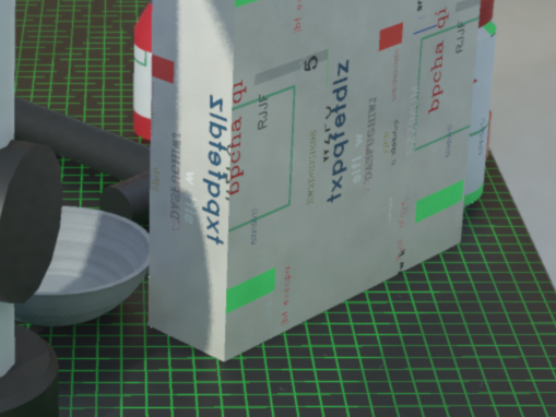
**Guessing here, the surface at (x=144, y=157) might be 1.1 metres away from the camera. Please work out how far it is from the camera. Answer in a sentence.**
It's about 1.121 metres away.

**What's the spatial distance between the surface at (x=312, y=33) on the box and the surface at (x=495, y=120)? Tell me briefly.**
About 2.195 metres apart.

